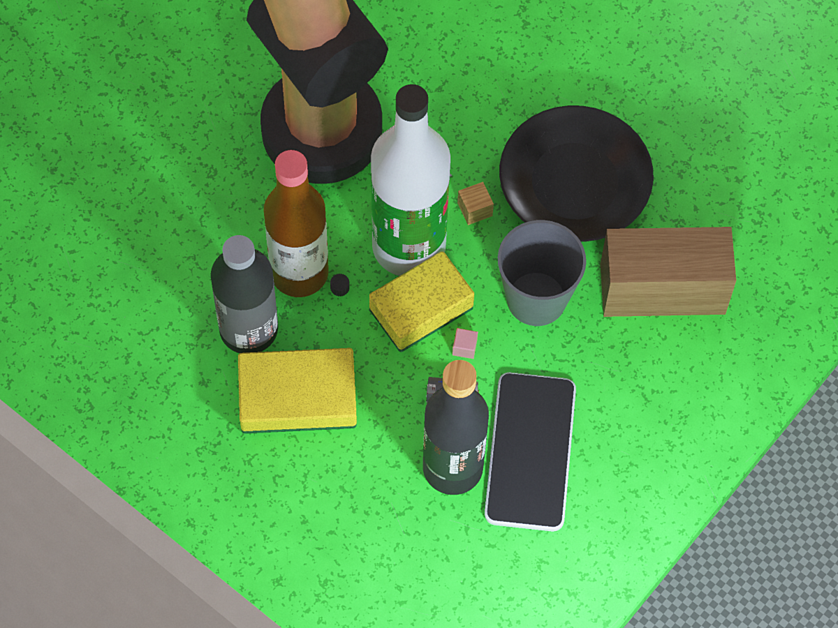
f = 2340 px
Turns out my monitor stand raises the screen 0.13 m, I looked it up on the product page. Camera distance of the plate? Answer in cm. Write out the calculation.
Real span ≈ 15.9 cm
Edge pixels: (505, 146), (649, 196)
Span in the image = √((649 − 505)² + (196 − 146)²) = 152 px
Depth = focal length × real span ÷ span in the image = 2340 × 15.9 ÷ 152 = 244.8 cm
